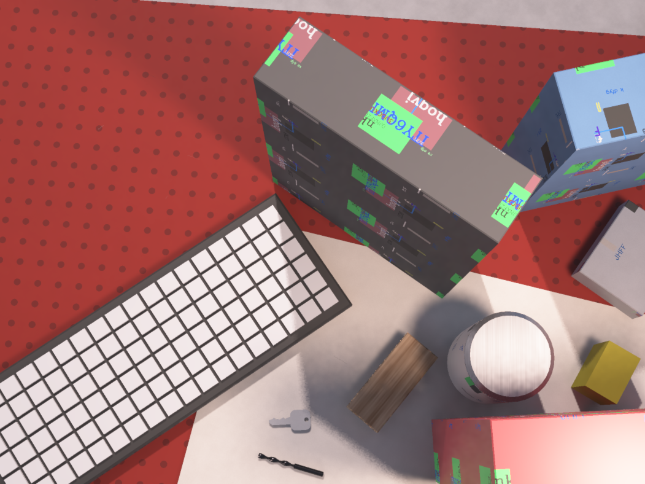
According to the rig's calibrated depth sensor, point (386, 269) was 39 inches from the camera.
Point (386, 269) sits 39 inches from the camera.
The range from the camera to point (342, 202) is 34.7 inches.
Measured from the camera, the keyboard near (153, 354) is 37.6 inches away.
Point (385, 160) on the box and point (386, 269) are 12.6 inches apart.
